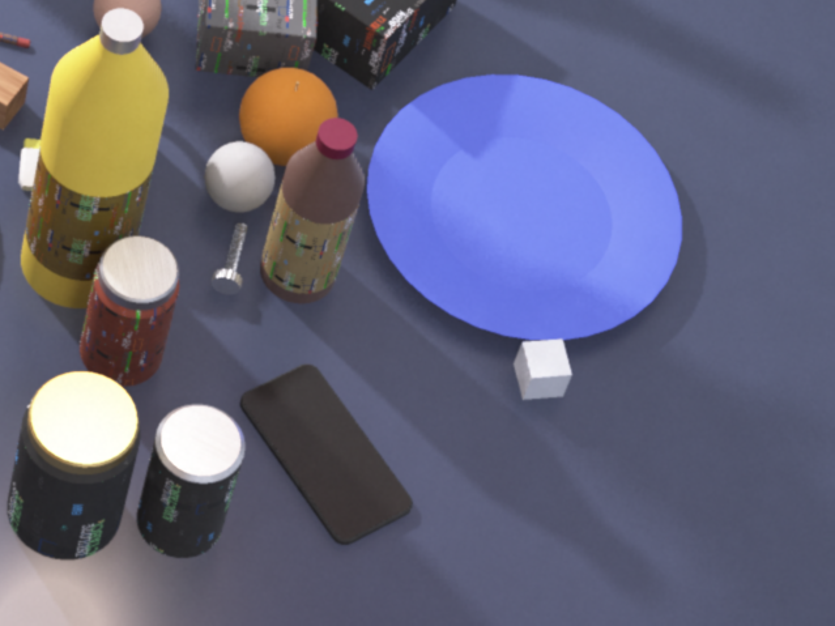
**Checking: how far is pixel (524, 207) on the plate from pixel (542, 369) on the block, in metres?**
0.18 m.

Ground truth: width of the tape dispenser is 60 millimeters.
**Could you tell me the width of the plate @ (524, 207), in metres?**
0.26 m.

